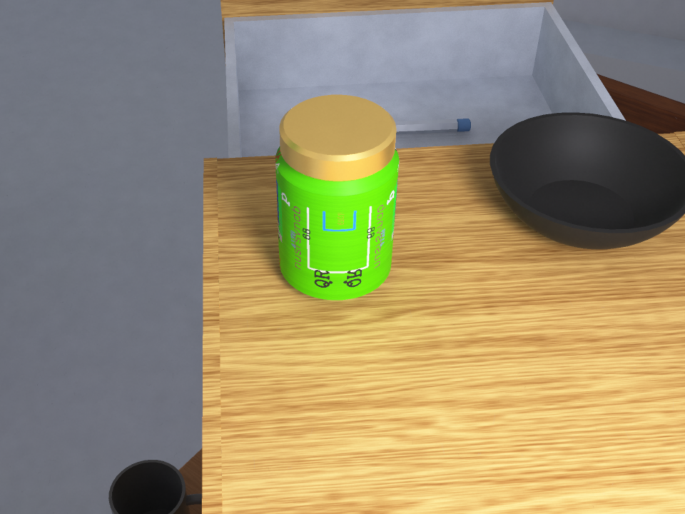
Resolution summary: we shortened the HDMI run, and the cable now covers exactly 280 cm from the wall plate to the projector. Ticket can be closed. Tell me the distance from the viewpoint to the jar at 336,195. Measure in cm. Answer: approx. 41.6 cm
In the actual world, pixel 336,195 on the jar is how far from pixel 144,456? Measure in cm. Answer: approx. 165.3 cm
